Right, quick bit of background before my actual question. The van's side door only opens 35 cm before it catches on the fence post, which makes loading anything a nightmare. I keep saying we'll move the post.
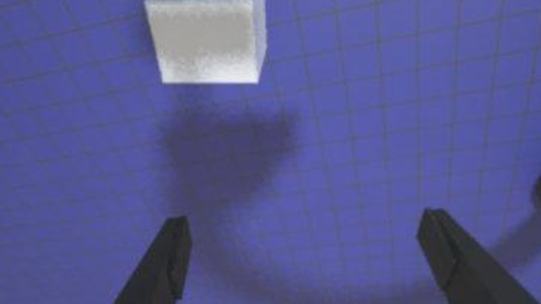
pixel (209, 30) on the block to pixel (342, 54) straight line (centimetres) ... 11
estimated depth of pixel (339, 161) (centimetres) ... 32
